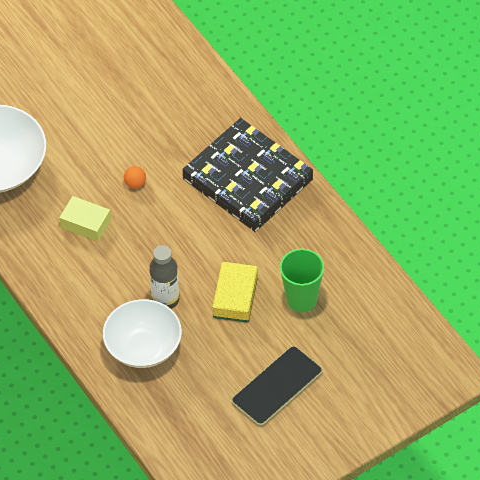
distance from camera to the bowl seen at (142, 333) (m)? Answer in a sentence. It's about 4.45 m away.
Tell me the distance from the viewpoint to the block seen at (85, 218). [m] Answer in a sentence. The block seen at (85, 218) sits about 4.56 m away.
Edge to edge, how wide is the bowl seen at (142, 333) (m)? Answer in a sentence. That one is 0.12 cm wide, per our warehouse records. 0.12 cm can't be right. It looks like about 0.12 m.
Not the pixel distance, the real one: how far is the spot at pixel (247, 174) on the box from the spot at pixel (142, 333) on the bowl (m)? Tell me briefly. Looks like 0.36 m.
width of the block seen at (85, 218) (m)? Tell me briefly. 0.08 m wide.
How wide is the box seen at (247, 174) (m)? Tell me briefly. Just about 0.18 m.
